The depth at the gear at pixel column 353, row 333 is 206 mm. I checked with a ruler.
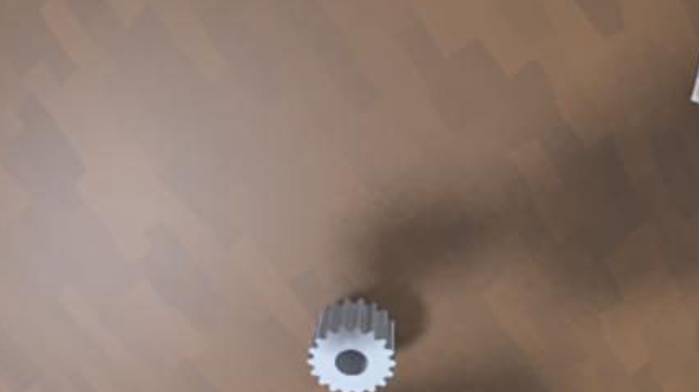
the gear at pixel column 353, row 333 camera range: 206 mm.
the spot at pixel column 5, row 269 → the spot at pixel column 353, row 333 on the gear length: 185 mm.
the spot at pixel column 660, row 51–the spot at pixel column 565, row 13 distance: 43 mm.
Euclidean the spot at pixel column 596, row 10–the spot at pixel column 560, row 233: 91 mm.
